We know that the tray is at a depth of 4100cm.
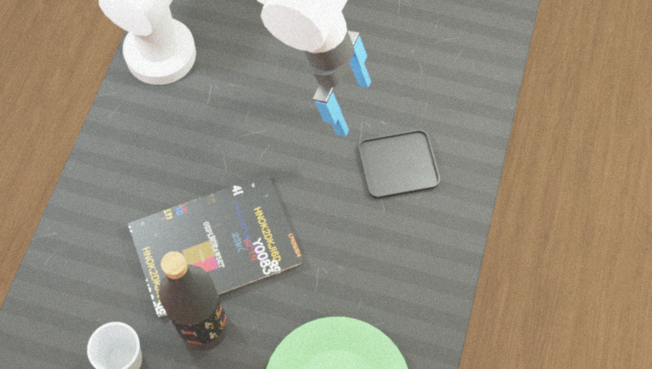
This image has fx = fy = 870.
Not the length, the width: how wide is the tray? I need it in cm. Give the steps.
4100cm can't be right, so I'll go by the picture.
Depth ≈ 146.5 cm
Endpoints: (363, 170), (434, 157)
Size in the image = √((434 - 363)² + (170 - 157)²) = 72 px
Physical size = depth × size in the image / focal length = 146.5 × 72 / 870 = 12.1 cm
